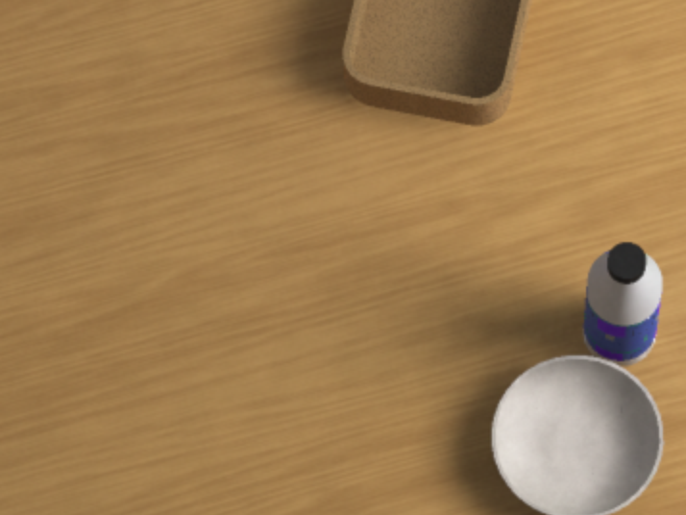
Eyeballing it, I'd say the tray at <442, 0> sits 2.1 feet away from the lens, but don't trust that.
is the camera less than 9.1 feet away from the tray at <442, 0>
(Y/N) N
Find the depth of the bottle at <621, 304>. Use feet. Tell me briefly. Somewhere near 11 feet.
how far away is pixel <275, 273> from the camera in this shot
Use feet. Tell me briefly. 11.6 feet or so.
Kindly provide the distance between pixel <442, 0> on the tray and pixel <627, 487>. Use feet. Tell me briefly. Around 1.5 feet, point to point.
